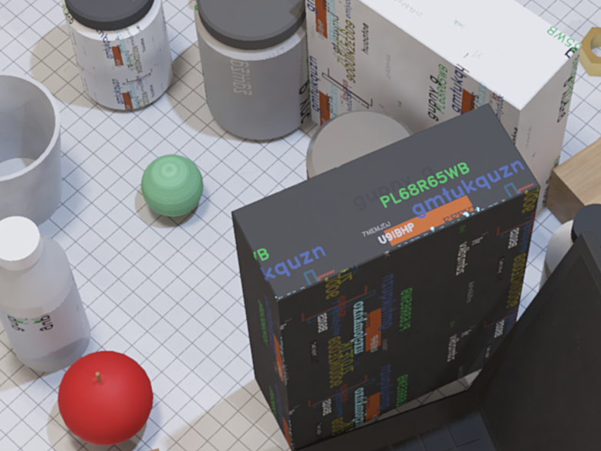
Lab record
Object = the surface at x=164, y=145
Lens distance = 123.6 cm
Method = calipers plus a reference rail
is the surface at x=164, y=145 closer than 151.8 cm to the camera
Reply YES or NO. YES
